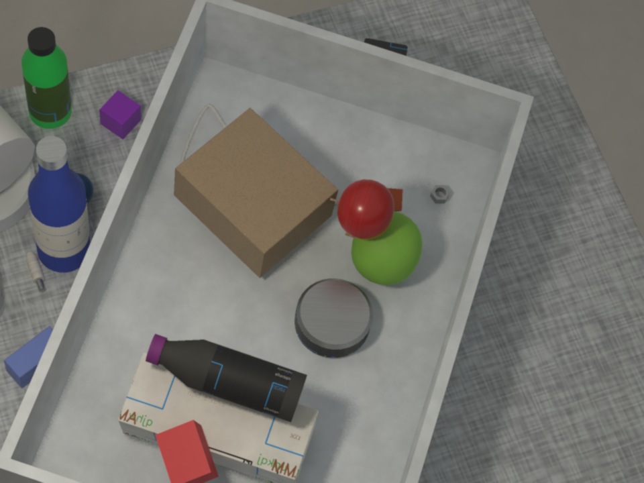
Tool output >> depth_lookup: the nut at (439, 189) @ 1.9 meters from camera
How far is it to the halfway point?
0.95 meters
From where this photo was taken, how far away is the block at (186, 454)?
~1.63 meters
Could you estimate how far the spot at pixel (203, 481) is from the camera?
~1.65 meters
